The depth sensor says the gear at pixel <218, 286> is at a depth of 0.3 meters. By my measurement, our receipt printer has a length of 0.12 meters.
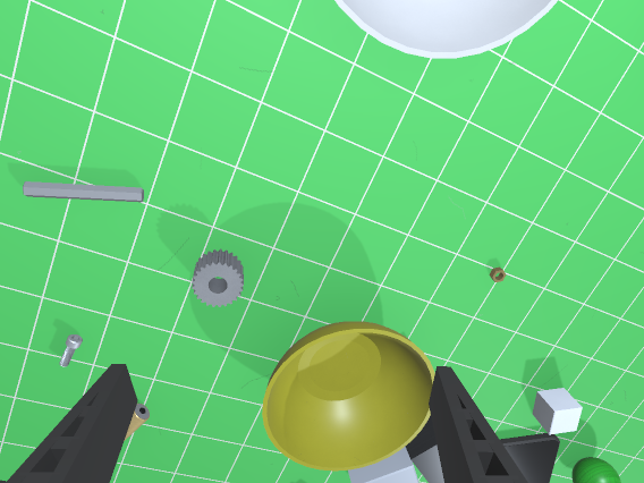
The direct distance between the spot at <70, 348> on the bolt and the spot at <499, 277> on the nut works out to 0.31 meters.
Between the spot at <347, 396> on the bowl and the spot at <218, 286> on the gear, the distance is 0.14 meters.
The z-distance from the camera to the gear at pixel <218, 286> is 0.3 meters.
